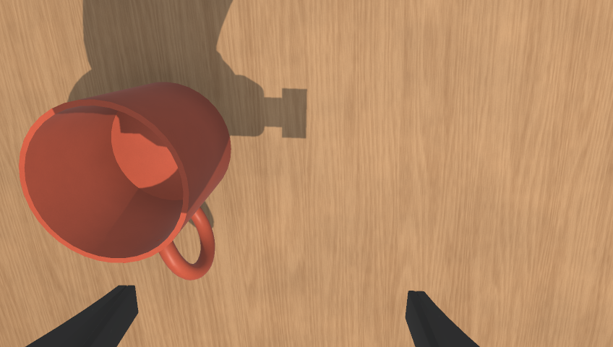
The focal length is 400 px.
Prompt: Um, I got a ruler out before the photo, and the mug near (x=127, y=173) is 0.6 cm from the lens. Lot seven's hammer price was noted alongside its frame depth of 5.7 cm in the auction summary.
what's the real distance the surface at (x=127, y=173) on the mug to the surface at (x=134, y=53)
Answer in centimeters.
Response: Approximately 8.7 cm

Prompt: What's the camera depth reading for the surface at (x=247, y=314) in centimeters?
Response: Approximately 33.7 cm

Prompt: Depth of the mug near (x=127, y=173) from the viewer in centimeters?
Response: That 0.6 cm doesn't fit this picture. I'd estimate 30 cm.

